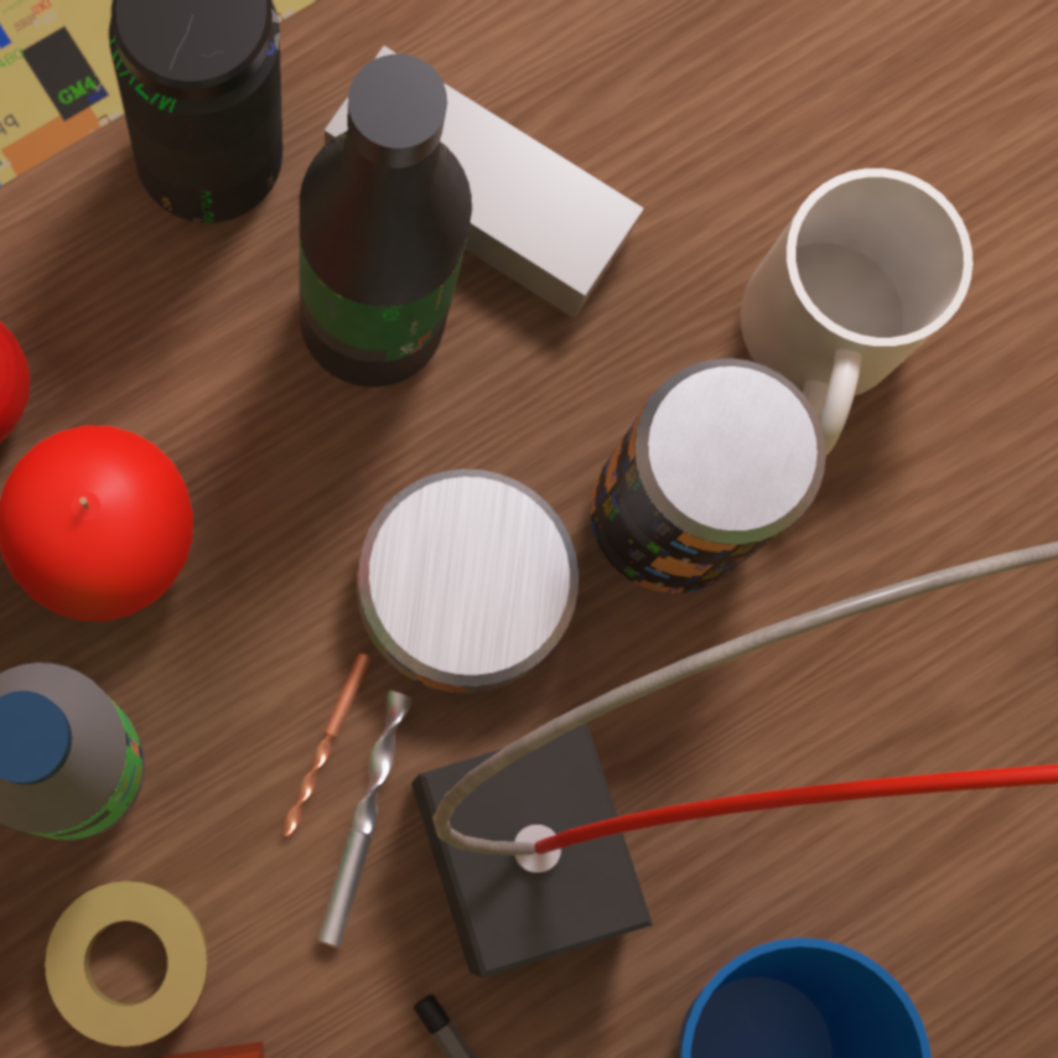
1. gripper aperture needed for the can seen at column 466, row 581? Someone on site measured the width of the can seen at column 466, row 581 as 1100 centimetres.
That 1100 centimetres doesn't fit this picture. I'd estimate 8.6 centimetres.
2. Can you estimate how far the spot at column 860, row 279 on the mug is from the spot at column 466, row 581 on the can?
About 21.3 centimetres
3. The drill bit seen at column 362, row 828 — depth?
About 80.3 centimetres
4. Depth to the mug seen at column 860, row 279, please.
About 84.5 centimetres
